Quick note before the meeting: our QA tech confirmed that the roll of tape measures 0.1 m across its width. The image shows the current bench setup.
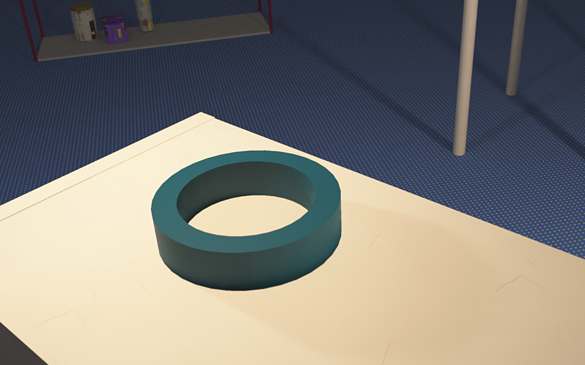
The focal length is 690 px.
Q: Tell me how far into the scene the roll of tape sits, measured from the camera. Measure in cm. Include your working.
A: True span = 10.0 cm (as stated)
Edge pixels: (154, 229), (341, 211)
Span in pixels = sqrt((341 - 154)**2 + (229 - 211)**2) = 188 px
Distance = focal length * true span / span in pixels = 690 * 10.0 / 188 = 36.7 cm
